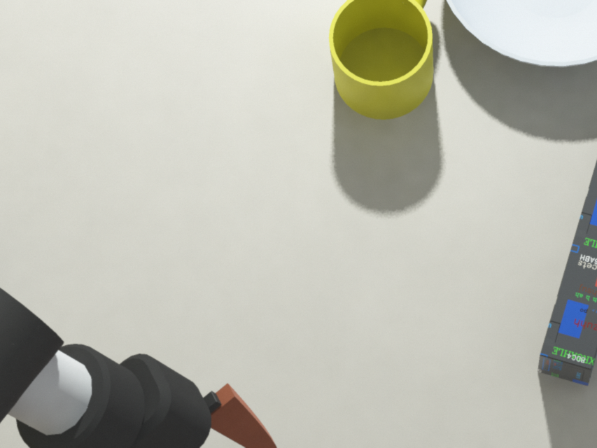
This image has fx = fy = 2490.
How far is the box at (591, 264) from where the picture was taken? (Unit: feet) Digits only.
5.8

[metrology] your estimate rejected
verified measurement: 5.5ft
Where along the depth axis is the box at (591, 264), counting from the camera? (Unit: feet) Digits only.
5.5

